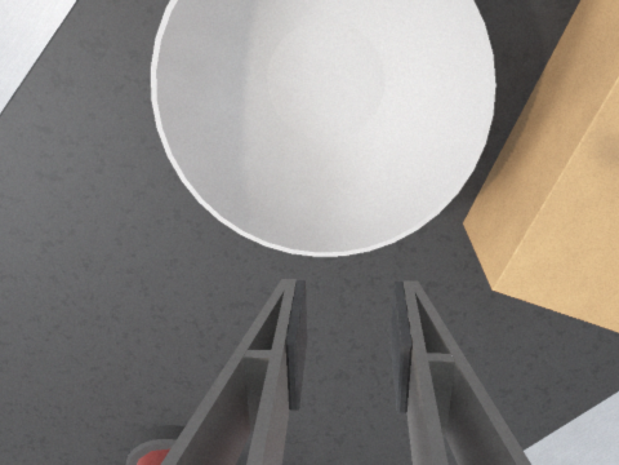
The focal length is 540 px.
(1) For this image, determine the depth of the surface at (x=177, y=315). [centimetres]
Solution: 47.1
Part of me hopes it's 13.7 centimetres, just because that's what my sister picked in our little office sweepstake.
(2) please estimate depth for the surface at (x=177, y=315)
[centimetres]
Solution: 47.1
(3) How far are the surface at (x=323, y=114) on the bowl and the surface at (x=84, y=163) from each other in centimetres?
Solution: 18.3
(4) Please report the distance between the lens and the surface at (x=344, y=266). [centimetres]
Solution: 43.9
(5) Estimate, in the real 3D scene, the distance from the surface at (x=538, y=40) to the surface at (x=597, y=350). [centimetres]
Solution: 27.3
